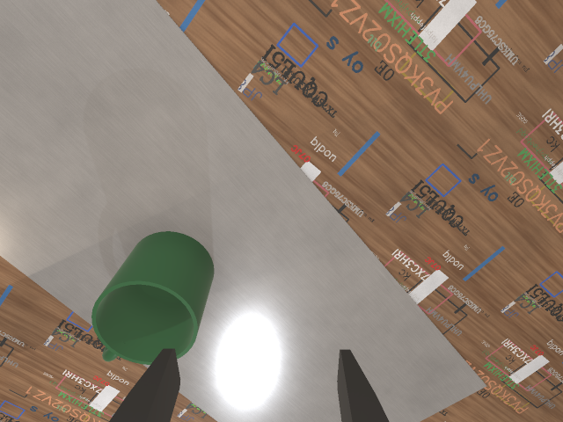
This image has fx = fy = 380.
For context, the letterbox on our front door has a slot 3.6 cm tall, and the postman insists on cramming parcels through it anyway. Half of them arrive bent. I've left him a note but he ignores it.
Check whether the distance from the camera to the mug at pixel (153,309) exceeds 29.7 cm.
Yes
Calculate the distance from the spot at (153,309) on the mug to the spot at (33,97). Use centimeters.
approx 20.4 cm
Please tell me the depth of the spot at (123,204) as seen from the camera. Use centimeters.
I'd estimate 33.5 cm.
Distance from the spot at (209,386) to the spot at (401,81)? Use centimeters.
Approximately 36.3 cm.
